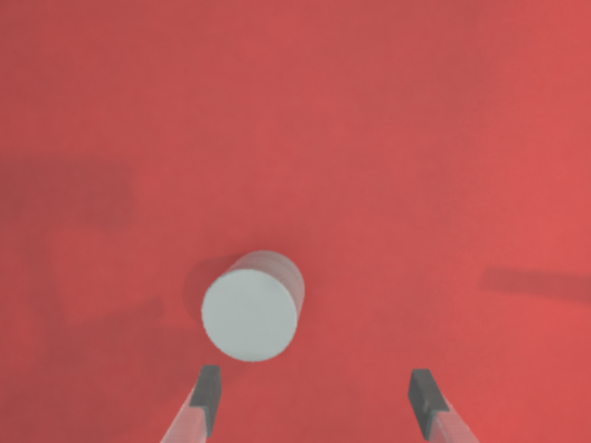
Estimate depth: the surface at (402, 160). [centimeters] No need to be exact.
The z-distance from the camera to the surface at (402, 160) is 21 centimeters.
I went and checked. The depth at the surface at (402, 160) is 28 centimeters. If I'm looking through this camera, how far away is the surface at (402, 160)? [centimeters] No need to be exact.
The range from the camera to the surface at (402, 160) is 28 centimeters.
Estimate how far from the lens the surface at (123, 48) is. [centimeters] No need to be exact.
Measured from the camera, the surface at (123, 48) is 29 centimeters away.
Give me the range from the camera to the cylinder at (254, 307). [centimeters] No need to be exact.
Seen from the camera, the cylinder at (254, 307) lies at a depth of 25 centimeters.
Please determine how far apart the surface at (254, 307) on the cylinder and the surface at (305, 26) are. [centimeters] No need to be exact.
Between the surface at (254, 307) on the cylinder and the surface at (305, 26), the distance is 22 centimeters.
